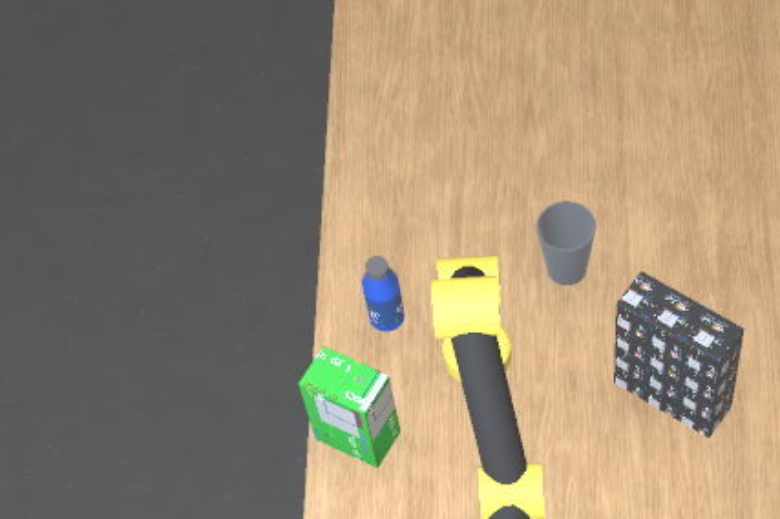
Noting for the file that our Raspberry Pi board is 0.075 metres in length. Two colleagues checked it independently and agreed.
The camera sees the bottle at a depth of 2.3 metres.
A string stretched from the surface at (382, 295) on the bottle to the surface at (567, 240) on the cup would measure 0.3 metres.
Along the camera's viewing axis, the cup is 2.4 metres out.
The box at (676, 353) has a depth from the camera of 2.1 metres.
